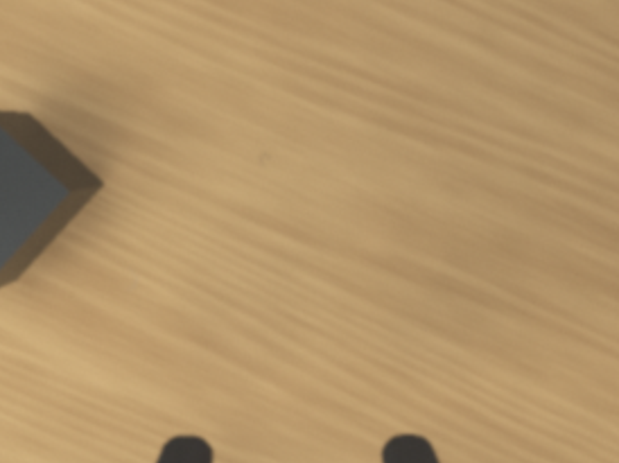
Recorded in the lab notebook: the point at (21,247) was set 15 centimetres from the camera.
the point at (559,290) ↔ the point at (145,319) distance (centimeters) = 10.9
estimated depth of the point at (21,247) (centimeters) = 15
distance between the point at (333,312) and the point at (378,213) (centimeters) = 2.9
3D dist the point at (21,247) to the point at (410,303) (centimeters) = 9.7
